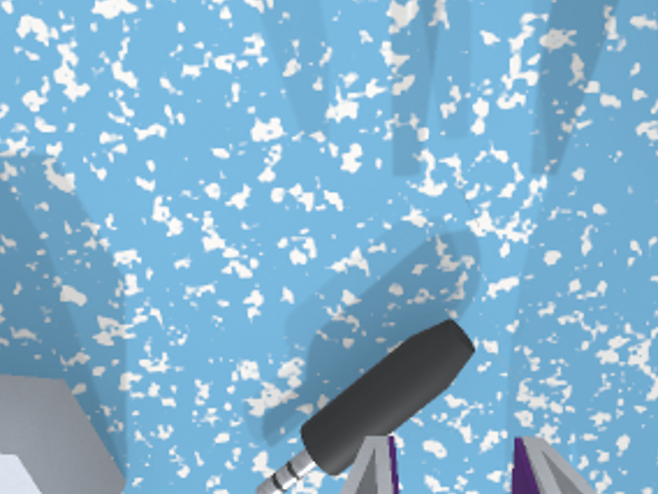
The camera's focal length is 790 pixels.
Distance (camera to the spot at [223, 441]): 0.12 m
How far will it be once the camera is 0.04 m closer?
That would be 0.08 m.
